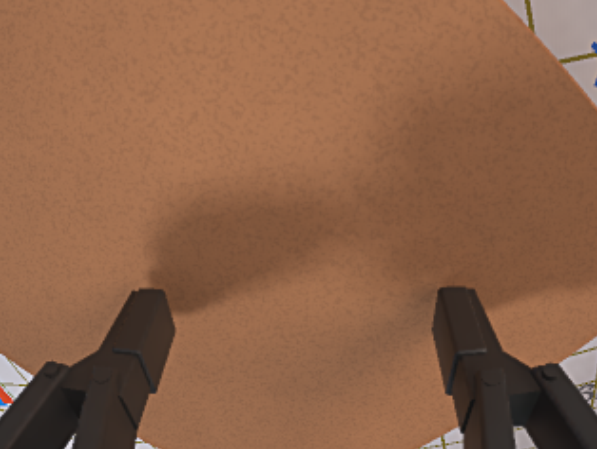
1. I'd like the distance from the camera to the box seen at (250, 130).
114 mm
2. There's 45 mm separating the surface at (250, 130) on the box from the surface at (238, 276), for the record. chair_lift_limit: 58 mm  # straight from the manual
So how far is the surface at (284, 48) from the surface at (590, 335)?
133 mm
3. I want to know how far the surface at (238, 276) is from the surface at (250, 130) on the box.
45 mm
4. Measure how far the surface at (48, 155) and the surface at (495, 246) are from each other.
124 mm
